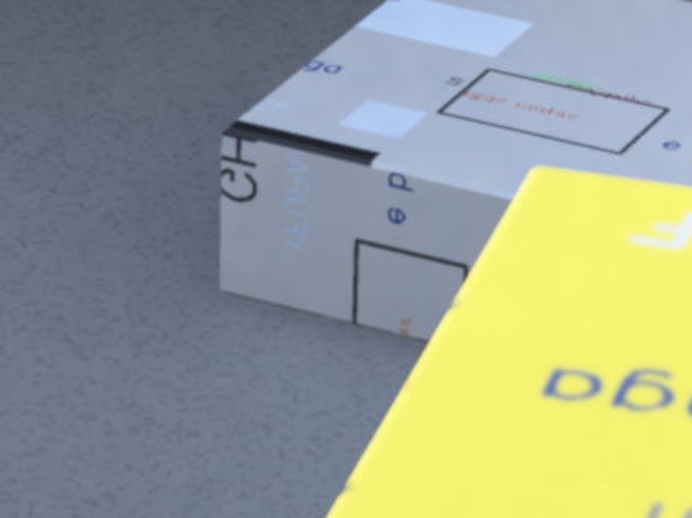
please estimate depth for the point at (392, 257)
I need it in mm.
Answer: 847
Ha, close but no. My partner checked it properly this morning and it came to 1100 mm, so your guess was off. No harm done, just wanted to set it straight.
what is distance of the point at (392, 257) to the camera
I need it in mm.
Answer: 1100
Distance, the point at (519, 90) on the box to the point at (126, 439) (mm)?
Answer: 121
